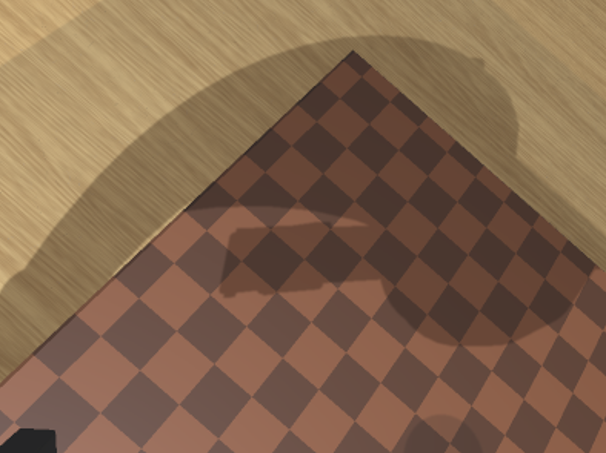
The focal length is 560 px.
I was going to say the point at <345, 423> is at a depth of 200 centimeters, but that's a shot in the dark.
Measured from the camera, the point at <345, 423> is 26.9 centimeters away.
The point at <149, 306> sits 26.3 centimeters from the camera.
